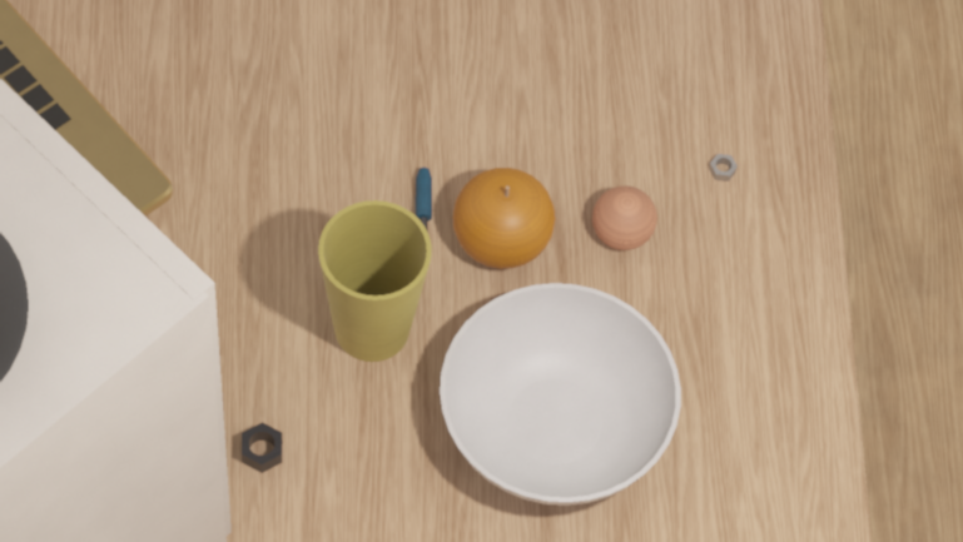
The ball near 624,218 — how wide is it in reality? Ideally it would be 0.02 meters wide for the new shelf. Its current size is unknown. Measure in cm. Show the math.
Distance ~ 190.9 cm
Opposite edges: (602, 240), (646, 196)
Size in pixels = sqrt((646 - 602)**2 + (240 - 196)**2) = 62 px
Focal length ~ 2920 px
Actual size = distance * size in pixels / focal length = 190.9 * 62 / 2920 = 4.1 cm
